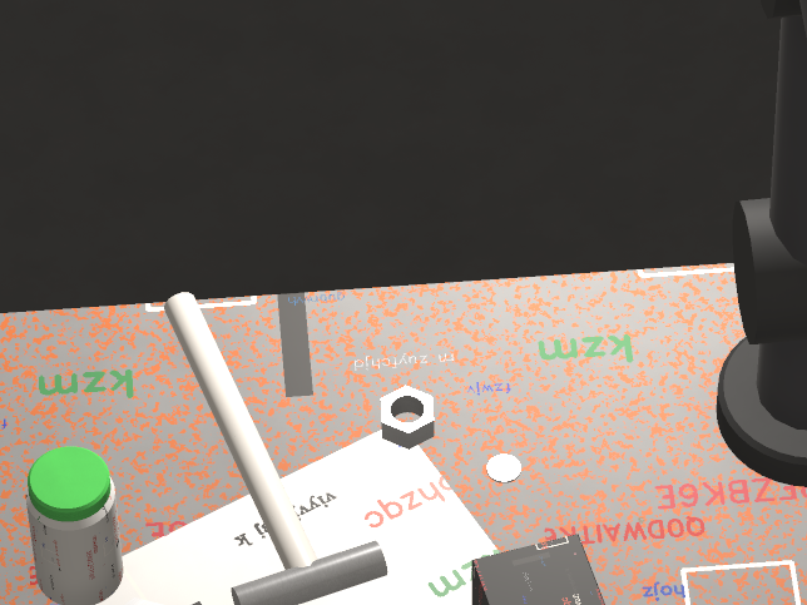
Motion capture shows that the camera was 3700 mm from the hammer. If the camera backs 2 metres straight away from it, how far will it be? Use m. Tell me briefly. Going by the figure you gave, it's 5.7 metres.
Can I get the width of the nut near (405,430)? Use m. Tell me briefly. 0.04 metres
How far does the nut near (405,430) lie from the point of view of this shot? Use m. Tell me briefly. Depth: 3.74 metres.
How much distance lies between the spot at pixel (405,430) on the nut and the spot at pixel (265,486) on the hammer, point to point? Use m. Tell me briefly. It comes to 0.13 metres.
